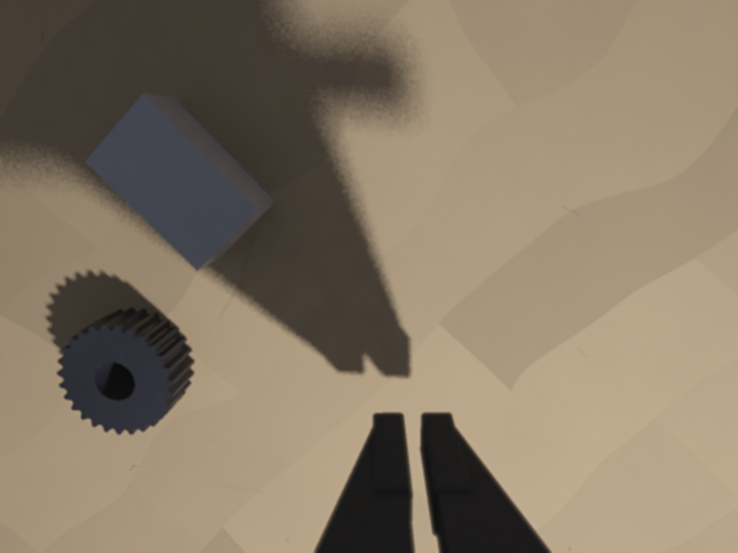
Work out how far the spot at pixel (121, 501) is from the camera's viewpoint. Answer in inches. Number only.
6.4

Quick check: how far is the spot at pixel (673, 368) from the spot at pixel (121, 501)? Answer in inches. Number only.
6.4

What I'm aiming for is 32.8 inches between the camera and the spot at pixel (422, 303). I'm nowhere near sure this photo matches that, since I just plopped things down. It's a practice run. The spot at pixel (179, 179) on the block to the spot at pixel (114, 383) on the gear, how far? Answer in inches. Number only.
2.4

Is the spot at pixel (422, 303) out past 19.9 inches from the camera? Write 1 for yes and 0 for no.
0

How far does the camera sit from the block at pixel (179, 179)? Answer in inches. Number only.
4.7

